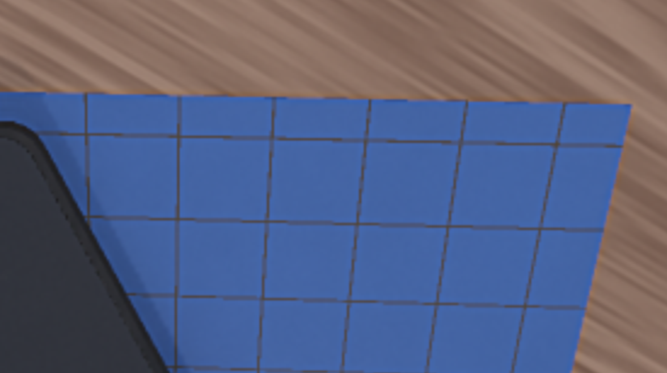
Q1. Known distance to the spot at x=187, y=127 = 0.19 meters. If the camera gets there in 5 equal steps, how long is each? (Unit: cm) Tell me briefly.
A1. It works out to 3.8 centimeters.

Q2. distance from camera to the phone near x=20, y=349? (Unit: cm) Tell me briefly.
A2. The depth is 20 centimeters.

